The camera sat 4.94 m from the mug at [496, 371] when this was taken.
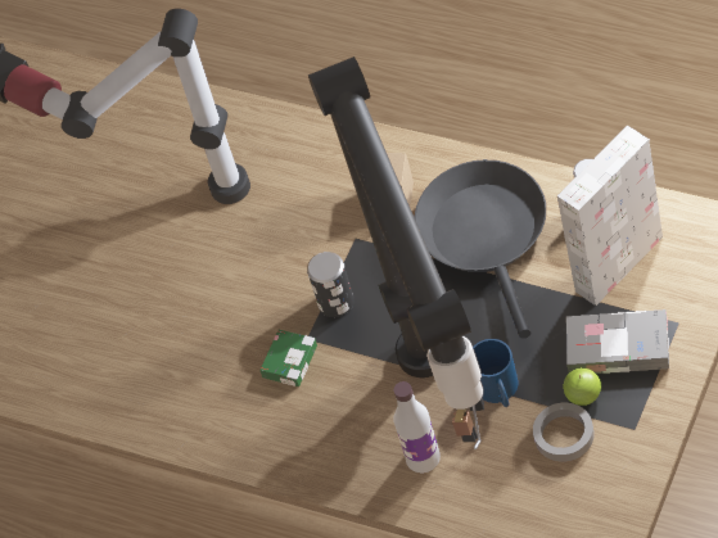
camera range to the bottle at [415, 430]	4.75 m
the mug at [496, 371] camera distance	4.94 m
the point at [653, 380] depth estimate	4.88 m
